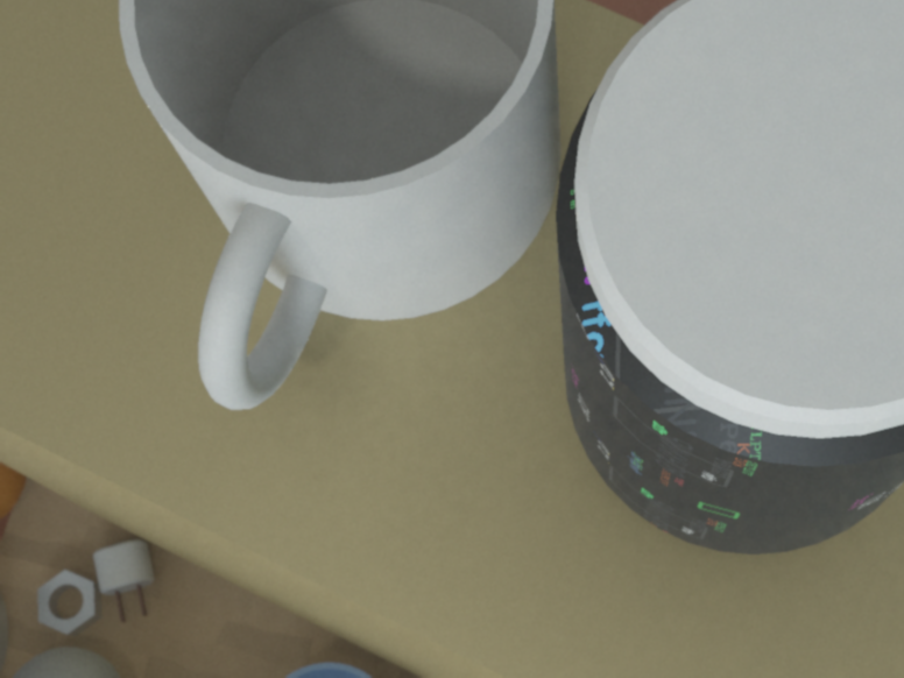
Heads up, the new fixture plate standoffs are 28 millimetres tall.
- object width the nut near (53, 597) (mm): 41
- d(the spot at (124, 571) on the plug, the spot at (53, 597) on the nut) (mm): 47
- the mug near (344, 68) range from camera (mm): 447
